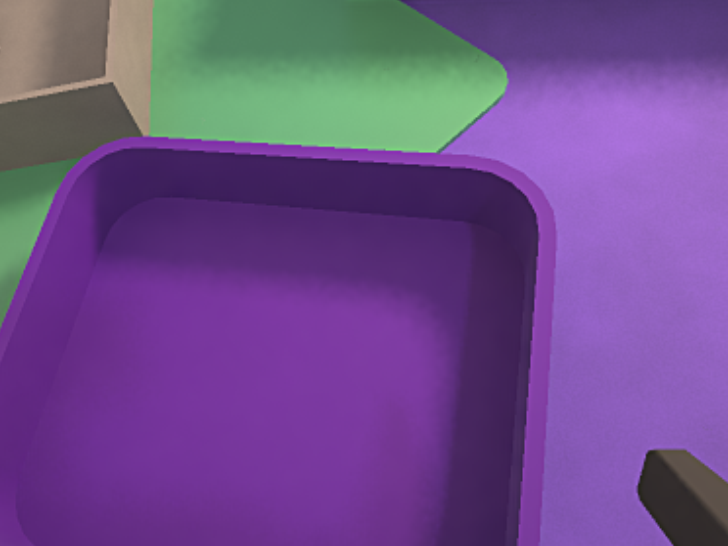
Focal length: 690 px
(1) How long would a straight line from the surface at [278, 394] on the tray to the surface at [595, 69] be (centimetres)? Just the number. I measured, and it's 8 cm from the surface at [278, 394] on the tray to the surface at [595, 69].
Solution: 8
